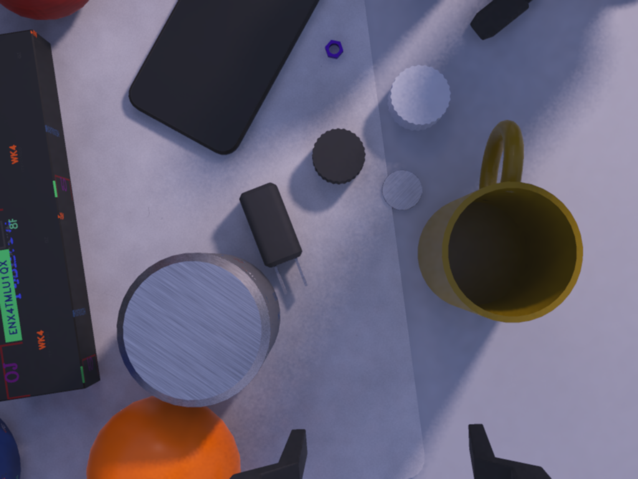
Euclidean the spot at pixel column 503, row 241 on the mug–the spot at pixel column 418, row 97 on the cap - 99 millimeters
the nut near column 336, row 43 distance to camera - 554 millimeters
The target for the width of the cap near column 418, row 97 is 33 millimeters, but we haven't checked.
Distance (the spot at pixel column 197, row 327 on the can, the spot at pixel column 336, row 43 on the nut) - 203 millimeters
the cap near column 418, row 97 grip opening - 34 millimeters
